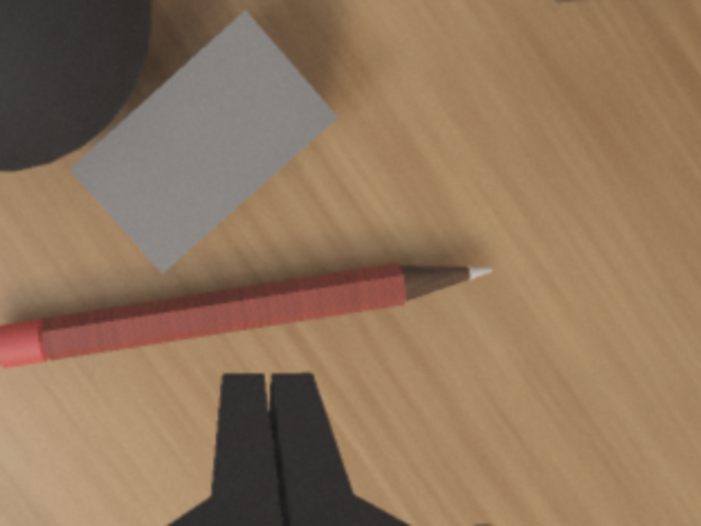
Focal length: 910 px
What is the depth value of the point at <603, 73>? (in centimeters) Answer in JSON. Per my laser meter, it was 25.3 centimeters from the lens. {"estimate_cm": 25.3}
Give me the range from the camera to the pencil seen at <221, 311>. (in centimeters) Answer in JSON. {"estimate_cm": 23.1}
